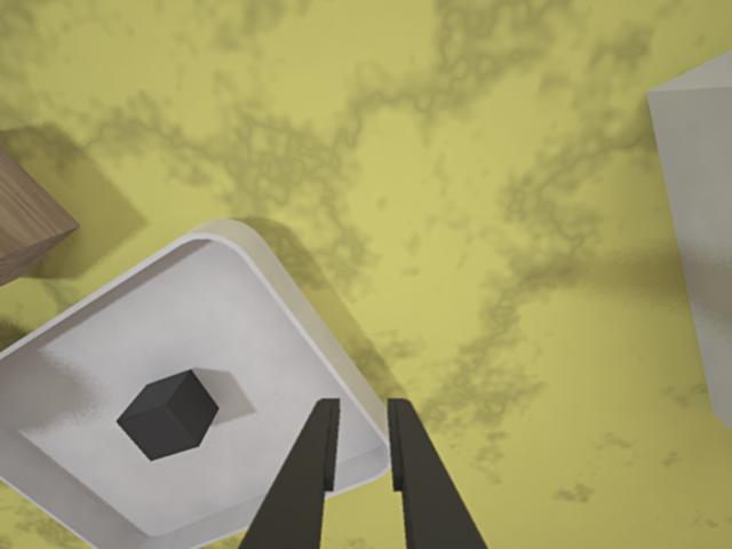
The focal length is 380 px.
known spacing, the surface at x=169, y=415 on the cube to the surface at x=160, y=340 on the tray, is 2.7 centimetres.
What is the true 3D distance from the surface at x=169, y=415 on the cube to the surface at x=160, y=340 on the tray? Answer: It's 2.7 centimetres.
